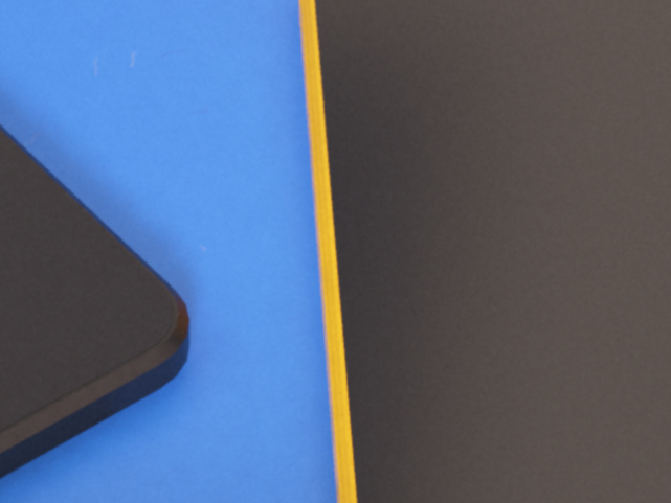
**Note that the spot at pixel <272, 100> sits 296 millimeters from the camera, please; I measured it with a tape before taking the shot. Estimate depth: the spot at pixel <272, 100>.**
The distance between the lens and the spot at pixel <272, 100> is 296 millimeters.

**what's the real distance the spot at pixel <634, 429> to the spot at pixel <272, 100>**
The distance from the spot at pixel <634, 429> to the spot at pixel <272, 100> is 68 millimeters.

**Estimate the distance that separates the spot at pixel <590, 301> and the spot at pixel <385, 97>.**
The spot at pixel <590, 301> and the spot at pixel <385, 97> are 39 millimeters apart.

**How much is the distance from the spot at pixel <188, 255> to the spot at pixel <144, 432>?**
The 3D distance between the spot at pixel <188, 255> and the spot at pixel <144, 432> comes to 26 millimeters.

